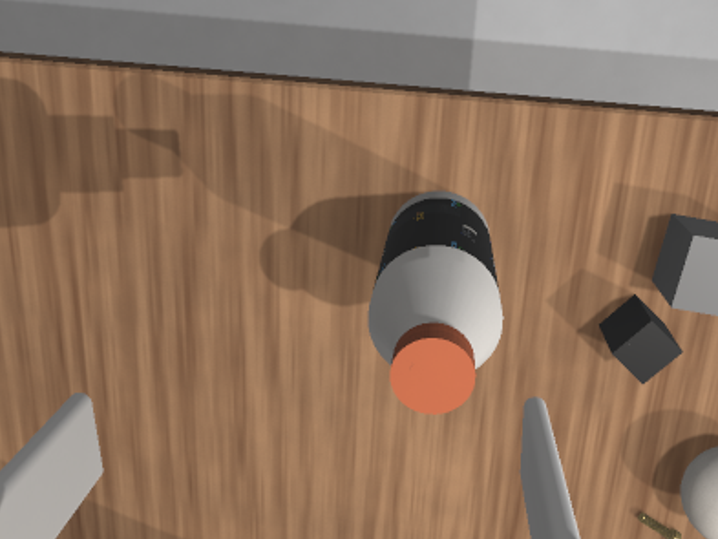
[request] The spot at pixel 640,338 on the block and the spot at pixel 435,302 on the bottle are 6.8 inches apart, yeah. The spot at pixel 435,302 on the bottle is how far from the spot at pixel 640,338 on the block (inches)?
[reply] 6.8 inches
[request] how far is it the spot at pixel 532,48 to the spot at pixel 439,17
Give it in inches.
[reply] 6.4 inches
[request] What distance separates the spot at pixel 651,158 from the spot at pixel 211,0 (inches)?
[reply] 39.3 inches
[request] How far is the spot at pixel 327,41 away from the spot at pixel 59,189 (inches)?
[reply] 33.6 inches
